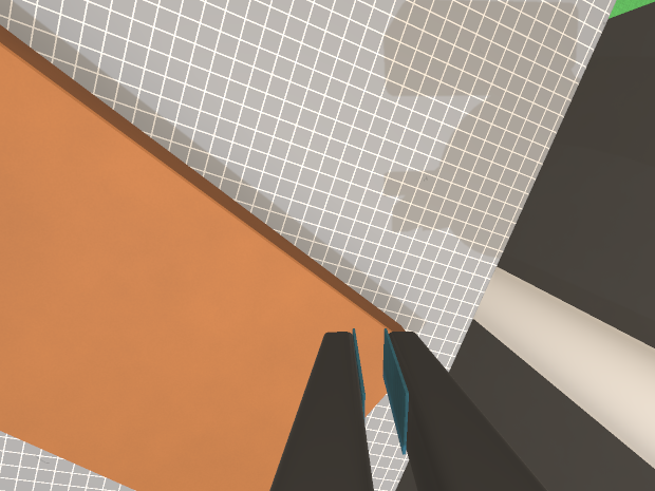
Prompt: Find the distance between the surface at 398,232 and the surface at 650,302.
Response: approx. 41.7 cm

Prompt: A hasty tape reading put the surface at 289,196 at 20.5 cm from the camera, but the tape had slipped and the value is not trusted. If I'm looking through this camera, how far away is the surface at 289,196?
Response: approx. 19.4 cm

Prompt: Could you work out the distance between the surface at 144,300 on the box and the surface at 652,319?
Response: approx. 53.3 cm

